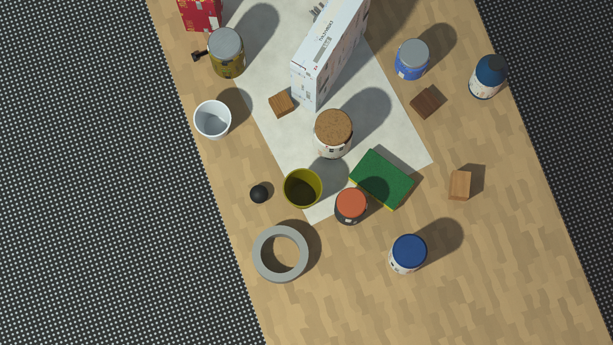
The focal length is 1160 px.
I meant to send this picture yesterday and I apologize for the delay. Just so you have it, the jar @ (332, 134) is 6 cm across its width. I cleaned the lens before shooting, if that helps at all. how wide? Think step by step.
Actual span ≈ 6.0 cm, as given
No estimate is needed, so the answer is 6.0 cm.
